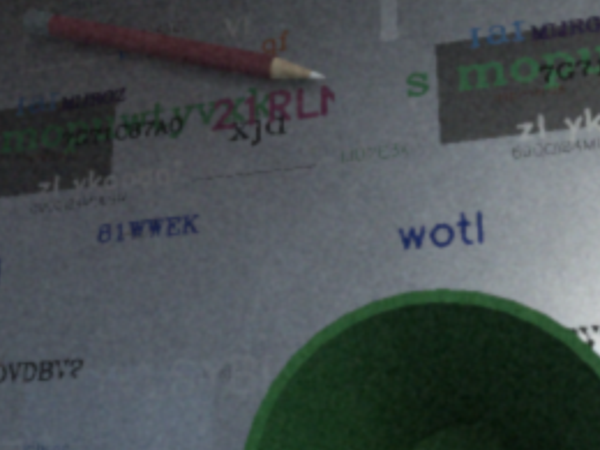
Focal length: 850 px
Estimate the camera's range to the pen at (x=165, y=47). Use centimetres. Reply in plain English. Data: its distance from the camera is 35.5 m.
About 35.5 centimeters, going by the photo. Is 35.5 m a typo?
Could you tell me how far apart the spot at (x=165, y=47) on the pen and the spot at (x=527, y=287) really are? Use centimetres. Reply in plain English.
Around 17.6 centimeters, point to point.
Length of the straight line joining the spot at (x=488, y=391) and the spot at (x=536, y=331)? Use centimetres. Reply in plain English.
Around 6.2 centimeters, point to point.
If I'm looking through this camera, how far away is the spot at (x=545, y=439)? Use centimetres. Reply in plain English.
It's 24.6 centimeters away.
